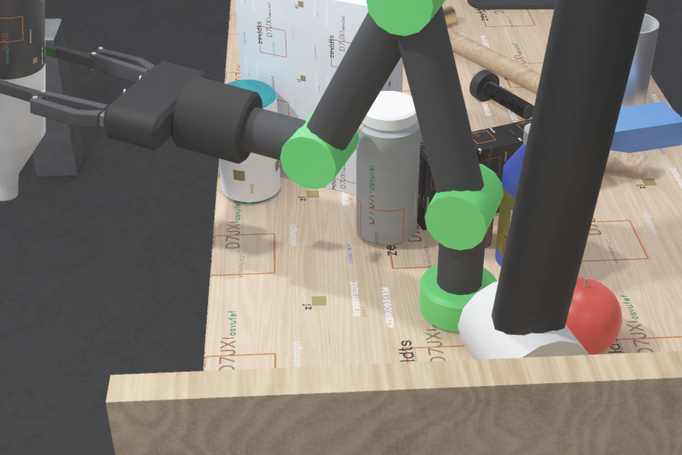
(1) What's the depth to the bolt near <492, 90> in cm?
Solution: 134 centimeters
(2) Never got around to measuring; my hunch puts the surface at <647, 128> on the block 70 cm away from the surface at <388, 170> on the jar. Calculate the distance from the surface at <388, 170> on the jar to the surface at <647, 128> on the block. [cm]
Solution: 37 centimeters
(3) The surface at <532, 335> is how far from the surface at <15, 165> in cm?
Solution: 62.6 centimeters
